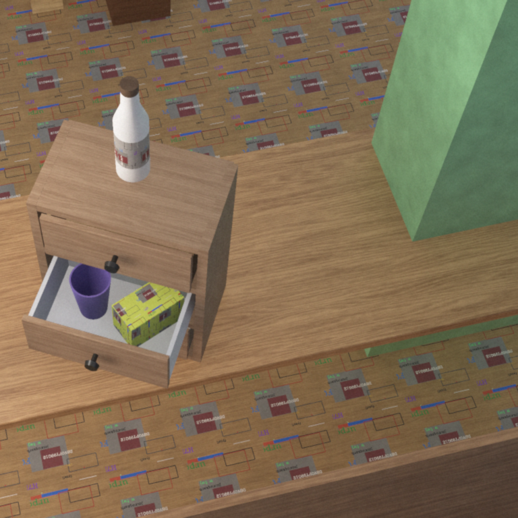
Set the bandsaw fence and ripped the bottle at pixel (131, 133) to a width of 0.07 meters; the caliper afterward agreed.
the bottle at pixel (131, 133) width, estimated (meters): 0.07
